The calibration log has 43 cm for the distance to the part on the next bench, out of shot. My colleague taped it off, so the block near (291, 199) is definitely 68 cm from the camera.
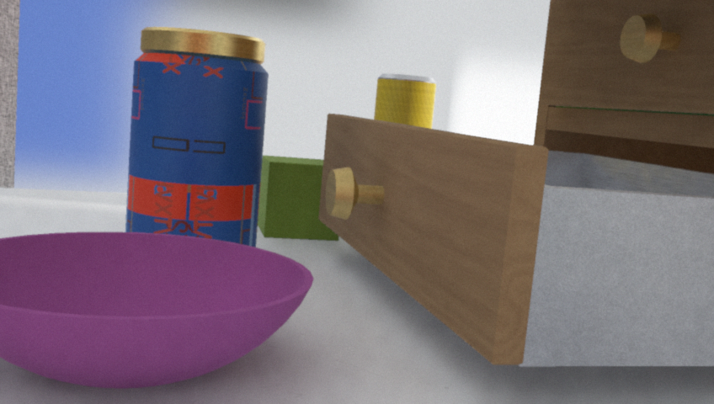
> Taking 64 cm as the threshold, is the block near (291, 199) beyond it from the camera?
Yes
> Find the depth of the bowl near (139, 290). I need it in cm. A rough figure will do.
41 cm
